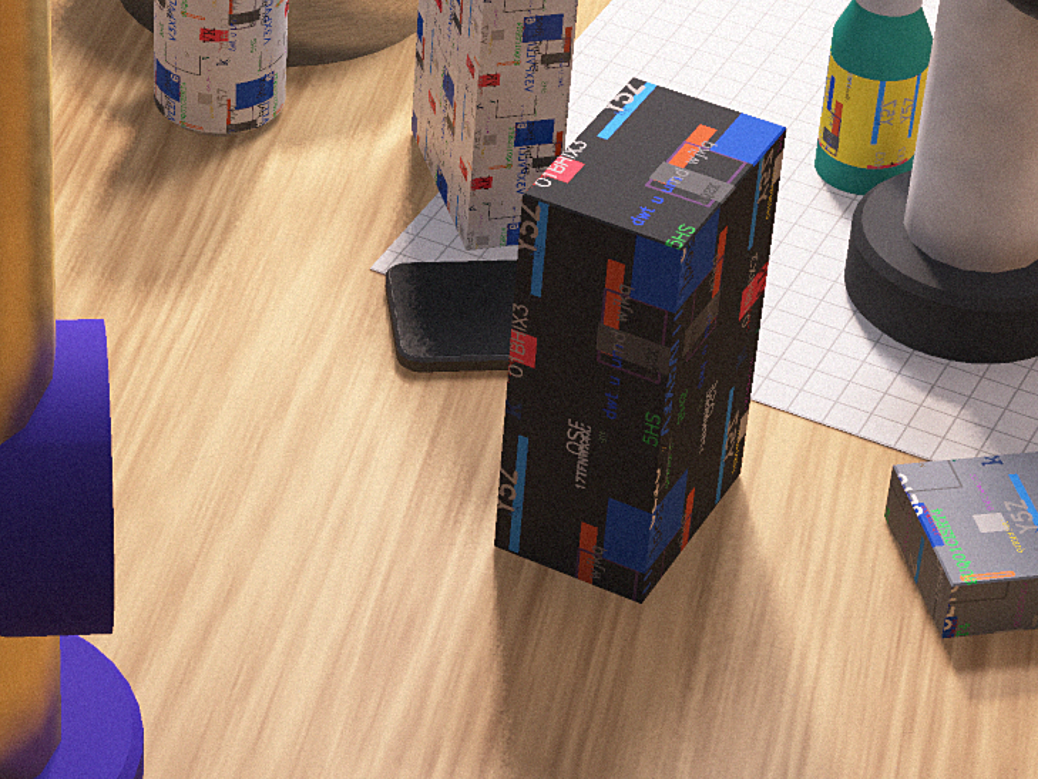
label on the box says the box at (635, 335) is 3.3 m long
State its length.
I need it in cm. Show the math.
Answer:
3.3 m can't be right, so I'll go by the picture.
Distance from the camera ≈ 136.1 cm
Edge pixels: (598, 586), (664, 87)
Size in the image = √((664 - 598)² + (586 - 87)²) = 503 px
Focal length ≈ 3520 px
Actual size = distance from the camera · size in the image / focal length = 136.1 · 503 / 3520 = 19.4 cm
